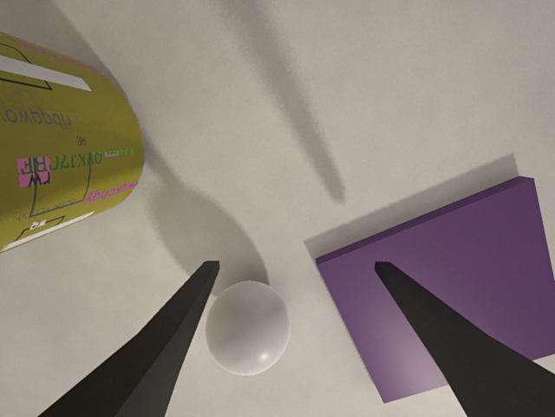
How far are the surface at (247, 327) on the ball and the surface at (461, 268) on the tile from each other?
Estimated: 11.2 cm.
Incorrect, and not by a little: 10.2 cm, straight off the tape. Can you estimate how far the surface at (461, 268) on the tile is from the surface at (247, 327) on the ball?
Straight line: 10.2 cm.
